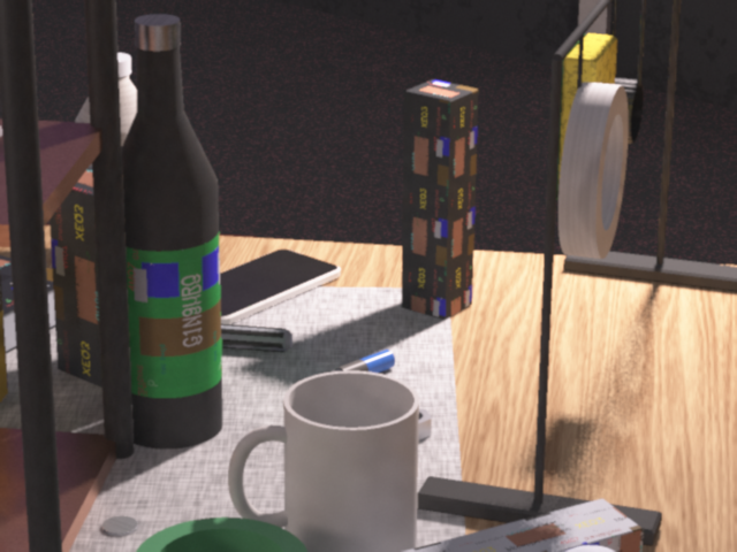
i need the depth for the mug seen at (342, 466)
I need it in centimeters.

127 cm

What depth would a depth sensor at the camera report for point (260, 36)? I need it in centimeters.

548 cm

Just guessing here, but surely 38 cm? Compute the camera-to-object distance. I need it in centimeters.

548 cm

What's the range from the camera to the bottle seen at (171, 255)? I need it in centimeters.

141 cm

